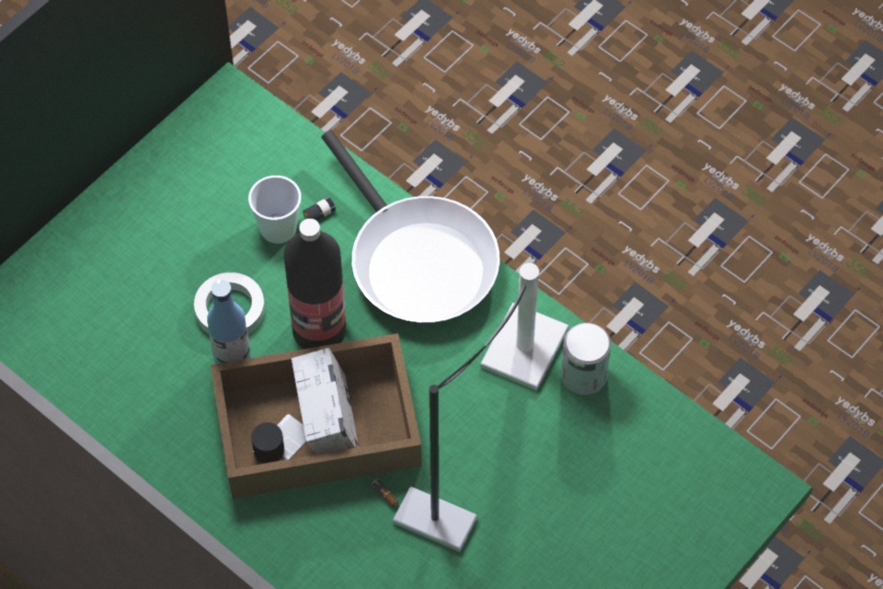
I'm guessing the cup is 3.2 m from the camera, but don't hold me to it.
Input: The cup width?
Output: approximately 0.08 m
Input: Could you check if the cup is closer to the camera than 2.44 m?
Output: no
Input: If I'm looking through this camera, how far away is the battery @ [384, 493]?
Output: approximately 3.58 m
